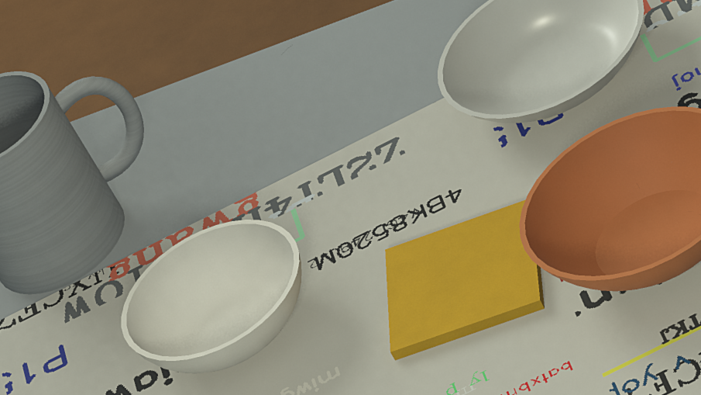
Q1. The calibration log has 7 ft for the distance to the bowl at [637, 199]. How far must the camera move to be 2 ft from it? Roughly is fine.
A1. 5 ft.

